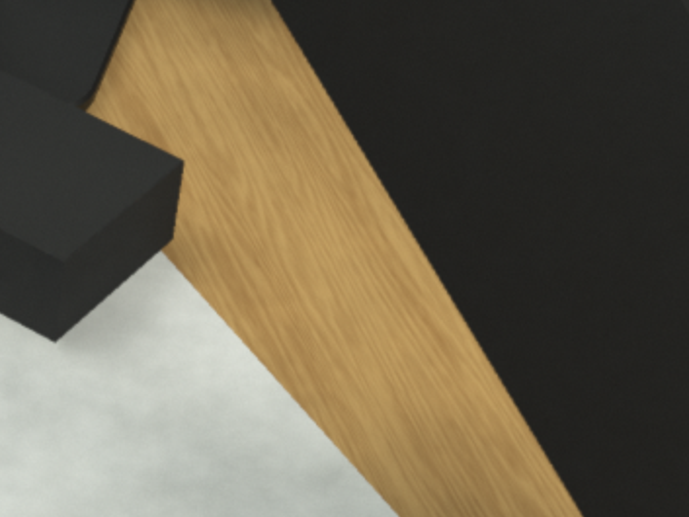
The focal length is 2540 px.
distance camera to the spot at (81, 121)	1.195 m.
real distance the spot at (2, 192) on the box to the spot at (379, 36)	0.914 m.
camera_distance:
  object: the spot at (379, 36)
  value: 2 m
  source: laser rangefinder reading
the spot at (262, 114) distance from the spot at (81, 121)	0.14 m.
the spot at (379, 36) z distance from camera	2 m.
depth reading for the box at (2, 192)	1.129 m.
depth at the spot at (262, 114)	1.292 m.
